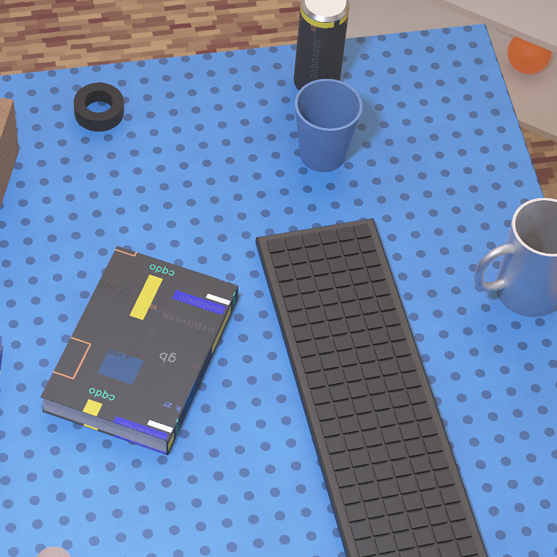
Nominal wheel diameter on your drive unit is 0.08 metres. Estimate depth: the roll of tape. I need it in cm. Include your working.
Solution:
Real span ~ 5.6 cm
Edge pixels: (74, 107), (123, 107)
Span in the image = 123 - 74 = 49 px
Focal length ~ 1780 px
Distance = focal length * real span / span in the image = 1780 * 5.6 / 49 = 203.4 cm
